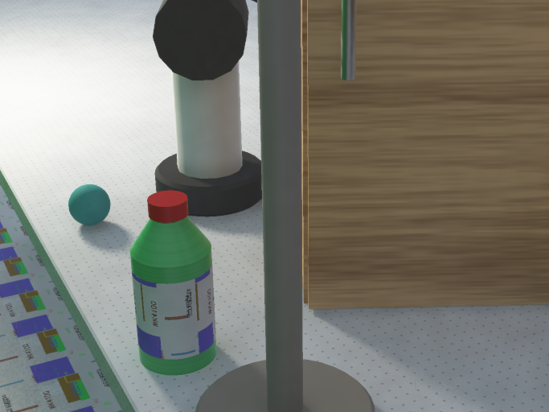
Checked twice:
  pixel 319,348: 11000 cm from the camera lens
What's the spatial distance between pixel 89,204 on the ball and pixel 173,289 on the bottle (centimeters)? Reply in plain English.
I'd say 28.4 cm.
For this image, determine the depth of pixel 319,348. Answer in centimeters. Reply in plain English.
That 11000 cm doesn't fit this picture. I'd estimate 75.6 cm.
